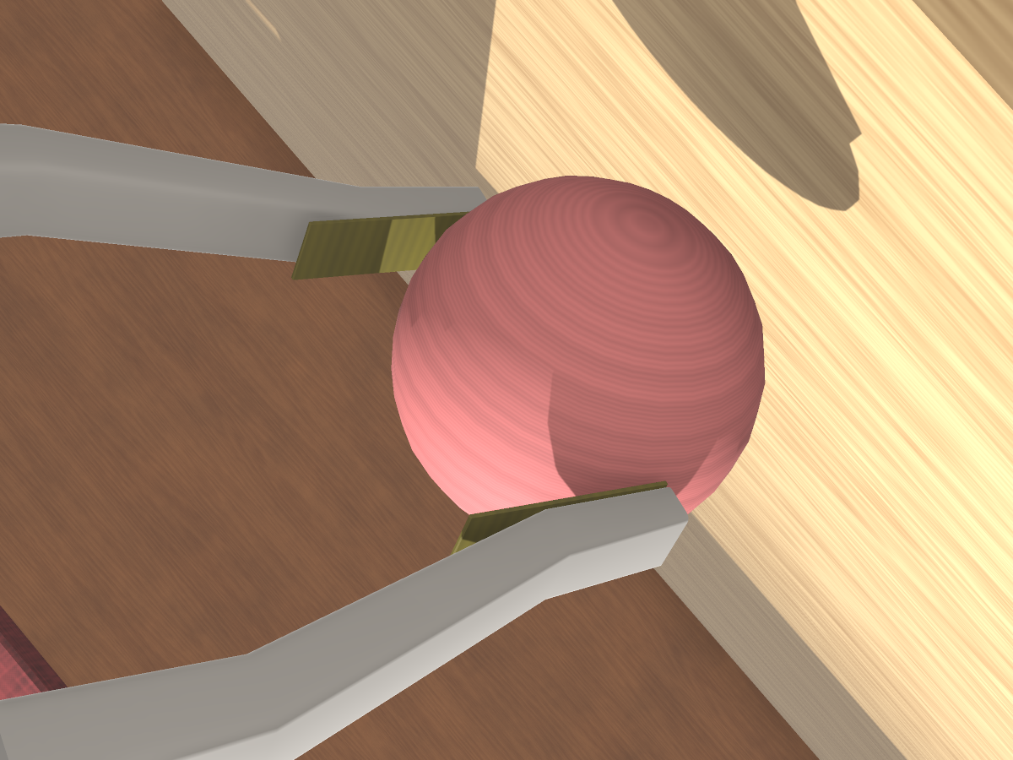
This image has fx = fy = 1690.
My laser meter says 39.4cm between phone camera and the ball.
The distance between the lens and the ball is 39.4cm.
